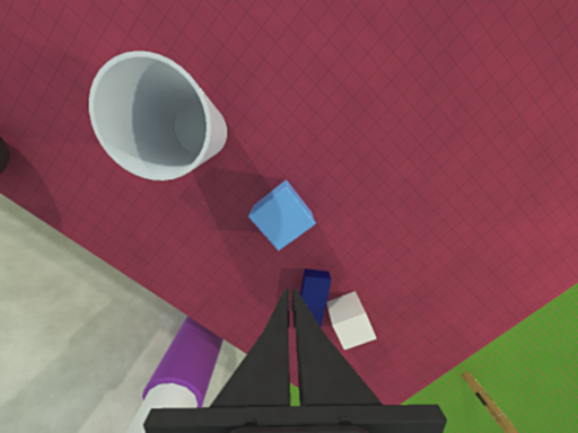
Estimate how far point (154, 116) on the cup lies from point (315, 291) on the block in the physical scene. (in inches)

around 10 inches

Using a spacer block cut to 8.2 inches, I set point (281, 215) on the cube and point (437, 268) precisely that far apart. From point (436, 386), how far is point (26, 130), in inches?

around 74.3 inches

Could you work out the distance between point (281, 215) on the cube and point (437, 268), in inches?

8.2 inches

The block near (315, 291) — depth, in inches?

around 10.2 inches

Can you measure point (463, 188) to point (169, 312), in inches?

around 26.5 inches

